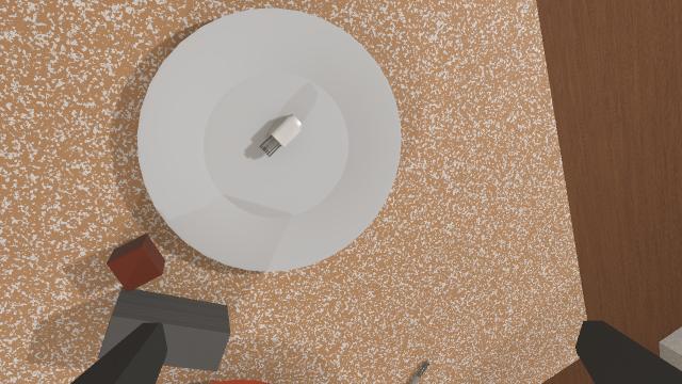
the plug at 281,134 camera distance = 35 centimeters.
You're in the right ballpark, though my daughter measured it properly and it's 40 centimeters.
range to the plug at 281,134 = 40 centimeters.
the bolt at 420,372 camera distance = 56 centimeters.
